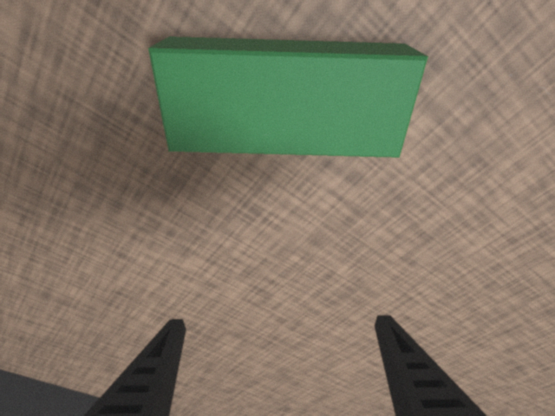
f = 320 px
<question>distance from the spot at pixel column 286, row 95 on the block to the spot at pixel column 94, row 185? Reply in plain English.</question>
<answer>Straight-line distance, the spot at pixel column 286, row 95 on the block to the spot at pixel column 94, row 185: 151 mm.</answer>
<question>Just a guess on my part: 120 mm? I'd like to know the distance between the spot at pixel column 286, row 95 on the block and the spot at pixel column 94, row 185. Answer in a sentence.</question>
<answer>A straight line from the spot at pixel column 286, row 95 on the block to the spot at pixel column 94, row 185 would be 151 mm long.</answer>
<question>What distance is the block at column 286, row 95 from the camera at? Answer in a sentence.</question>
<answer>The block at column 286, row 95 is at a depth of 143 mm.</answer>
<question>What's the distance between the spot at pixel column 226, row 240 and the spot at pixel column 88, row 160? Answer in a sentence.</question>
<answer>The vector from the spot at pixel column 226, row 240 to the spot at pixel column 88, row 160 has a length of 107 mm.</answer>
